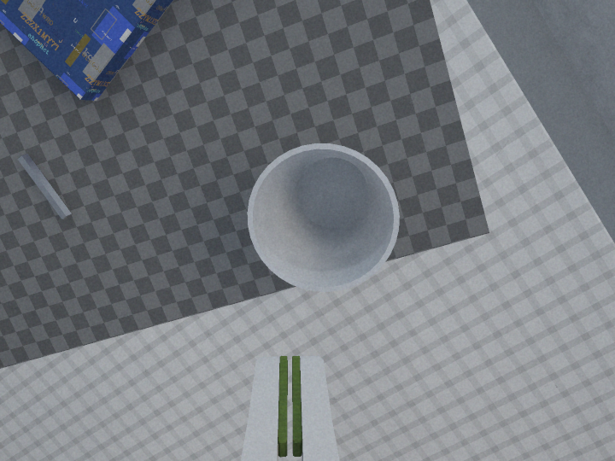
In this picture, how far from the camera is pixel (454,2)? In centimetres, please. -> It's 29.7 cm away.
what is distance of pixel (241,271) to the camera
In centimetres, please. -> It's roughly 36.1 cm from the lens.
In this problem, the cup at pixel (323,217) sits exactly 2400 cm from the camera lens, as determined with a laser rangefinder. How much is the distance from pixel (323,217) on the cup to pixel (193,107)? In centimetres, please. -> I'd say 12.5 cm.
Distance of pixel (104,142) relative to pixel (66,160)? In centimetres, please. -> Around 3.7 cm, point to point.
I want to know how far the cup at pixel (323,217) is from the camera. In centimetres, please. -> 2400 cm can't be right. It looks like about 33.9 cm.
